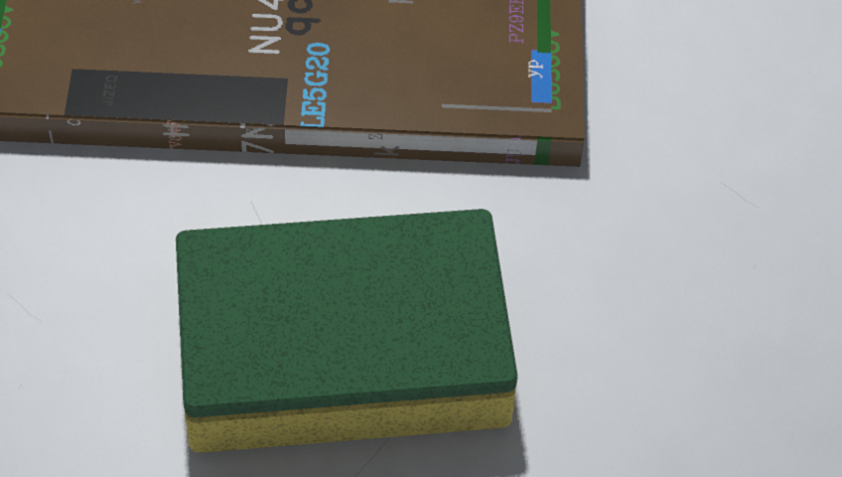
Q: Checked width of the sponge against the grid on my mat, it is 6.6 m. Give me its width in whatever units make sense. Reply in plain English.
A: Roughly 6.6 cm. The 6.6 m figure must have the wrong number or unit.
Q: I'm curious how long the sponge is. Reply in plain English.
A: Approximately 9.4 cm.
